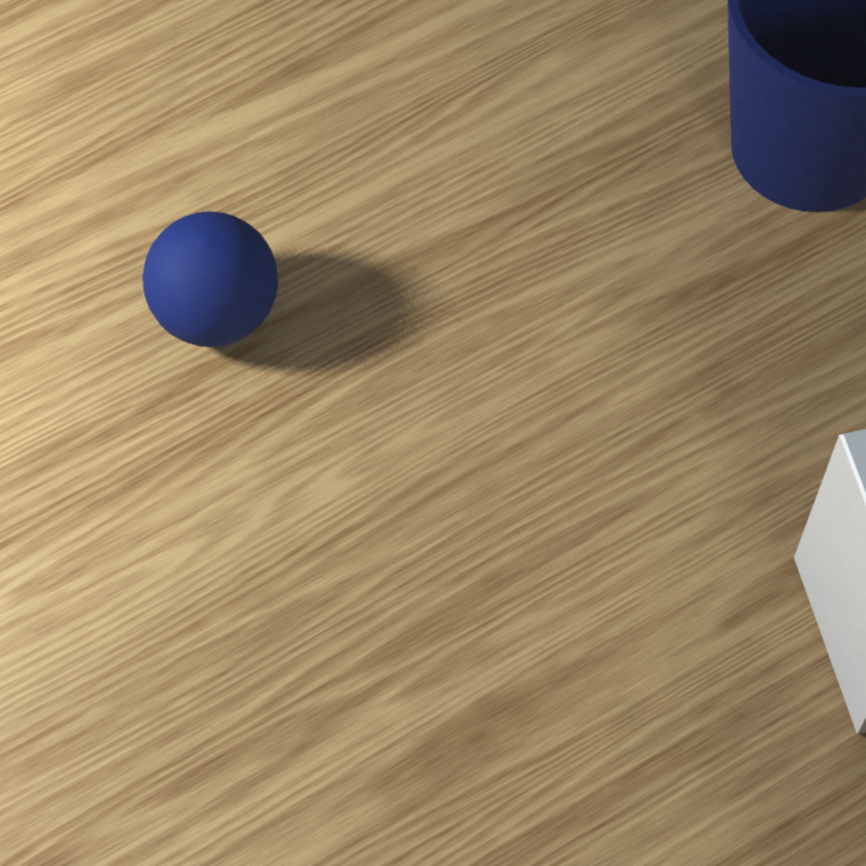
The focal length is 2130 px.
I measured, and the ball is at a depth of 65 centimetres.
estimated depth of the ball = 65 centimetres.
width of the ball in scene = 4 centimetres.
